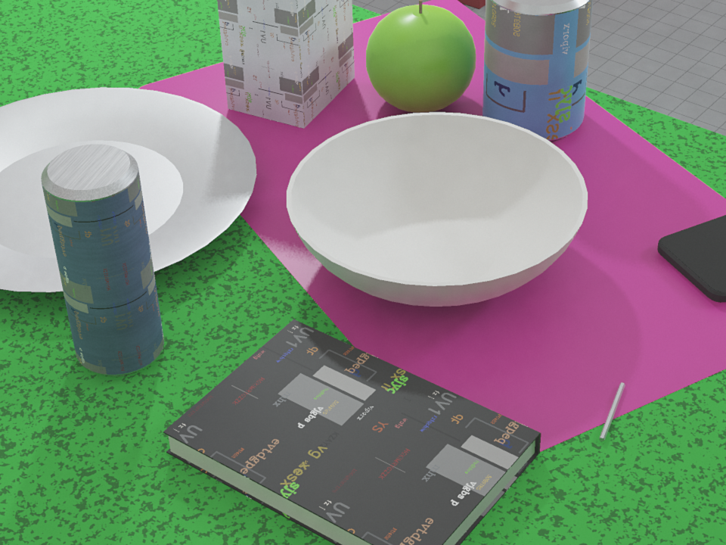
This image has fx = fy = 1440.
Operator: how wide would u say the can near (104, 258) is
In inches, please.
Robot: 2
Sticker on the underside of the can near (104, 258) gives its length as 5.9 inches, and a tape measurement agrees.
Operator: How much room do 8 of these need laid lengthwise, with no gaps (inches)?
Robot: 47.2
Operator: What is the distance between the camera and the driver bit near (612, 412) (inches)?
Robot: 34.5
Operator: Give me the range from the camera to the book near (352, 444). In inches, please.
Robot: 33.1
